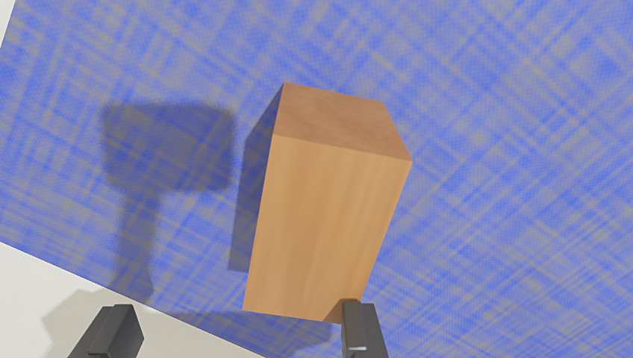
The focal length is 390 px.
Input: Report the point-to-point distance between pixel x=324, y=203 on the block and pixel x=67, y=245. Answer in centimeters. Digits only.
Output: 15
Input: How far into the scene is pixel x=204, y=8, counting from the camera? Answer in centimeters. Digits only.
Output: 14.2
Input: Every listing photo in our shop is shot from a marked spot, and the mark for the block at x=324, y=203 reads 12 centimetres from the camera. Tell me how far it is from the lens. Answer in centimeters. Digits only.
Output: 12
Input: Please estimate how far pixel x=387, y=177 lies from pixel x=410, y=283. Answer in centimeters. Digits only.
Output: 11.5
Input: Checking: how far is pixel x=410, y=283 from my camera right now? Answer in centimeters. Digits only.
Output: 21.1
